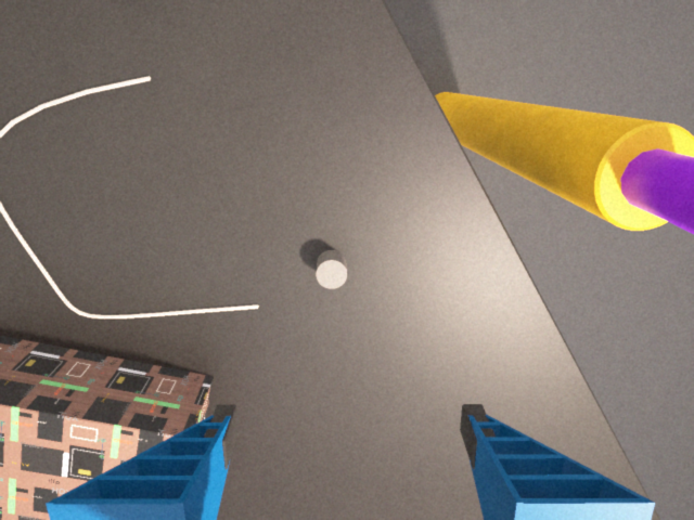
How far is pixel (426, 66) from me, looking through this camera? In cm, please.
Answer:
110
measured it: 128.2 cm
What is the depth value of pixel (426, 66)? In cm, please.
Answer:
128.2
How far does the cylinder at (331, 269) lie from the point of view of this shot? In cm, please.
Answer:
49.2
